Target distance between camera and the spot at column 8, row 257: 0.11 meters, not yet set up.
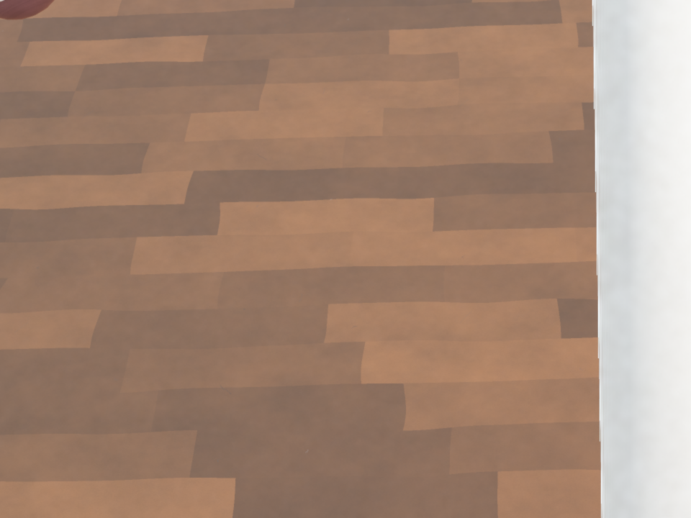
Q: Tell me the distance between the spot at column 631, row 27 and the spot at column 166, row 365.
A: 0.788 meters
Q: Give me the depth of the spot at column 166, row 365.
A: 1.56 meters
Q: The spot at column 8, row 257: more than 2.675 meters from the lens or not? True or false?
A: false
